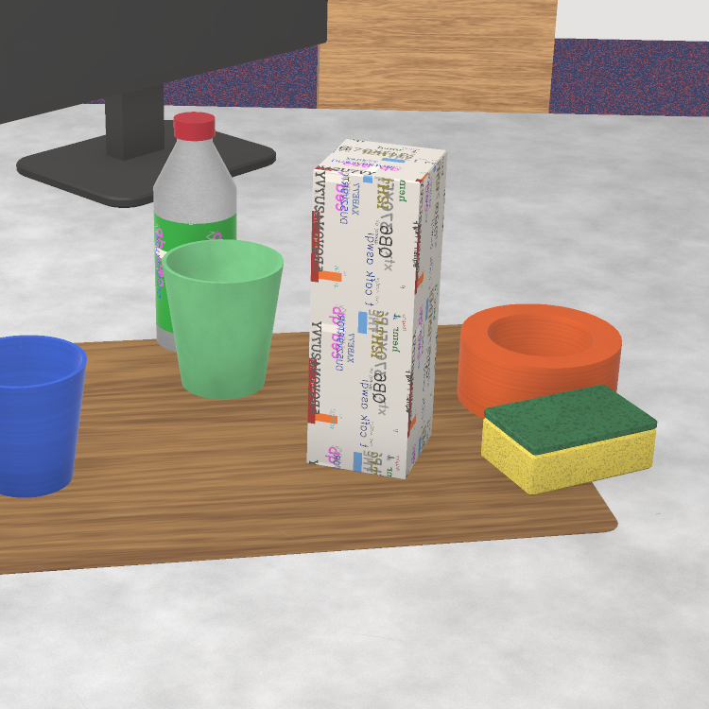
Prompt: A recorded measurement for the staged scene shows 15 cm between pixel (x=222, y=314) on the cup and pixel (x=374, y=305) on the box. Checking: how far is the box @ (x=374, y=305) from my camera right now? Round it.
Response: 106 cm

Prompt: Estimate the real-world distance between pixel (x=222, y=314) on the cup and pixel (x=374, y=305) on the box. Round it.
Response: 15 cm

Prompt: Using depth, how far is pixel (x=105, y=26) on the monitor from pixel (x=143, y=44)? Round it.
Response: 5 cm

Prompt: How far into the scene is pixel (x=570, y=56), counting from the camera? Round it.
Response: 543 cm

